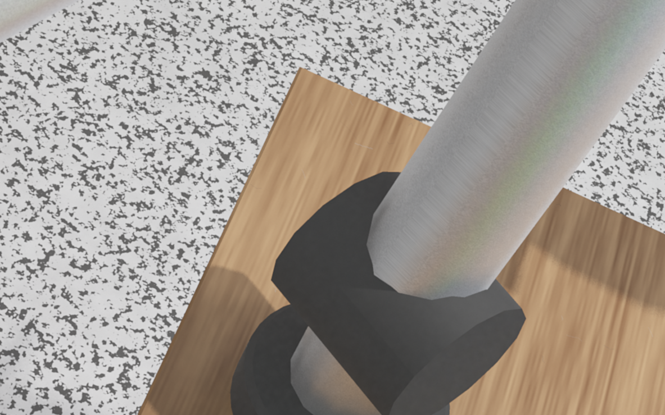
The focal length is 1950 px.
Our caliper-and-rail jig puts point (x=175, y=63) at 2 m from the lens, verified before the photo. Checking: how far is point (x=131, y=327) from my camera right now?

Approximately 1.762 m

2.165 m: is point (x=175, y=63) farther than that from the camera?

No

